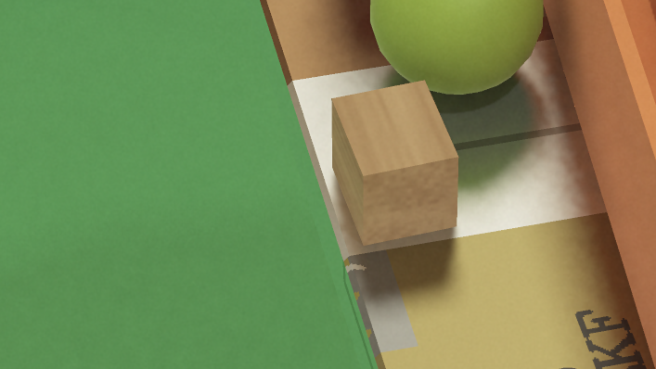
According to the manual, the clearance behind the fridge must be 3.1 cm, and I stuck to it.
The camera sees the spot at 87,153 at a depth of 245 cm.
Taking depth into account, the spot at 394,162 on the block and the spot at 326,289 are 125.9 cm apart.
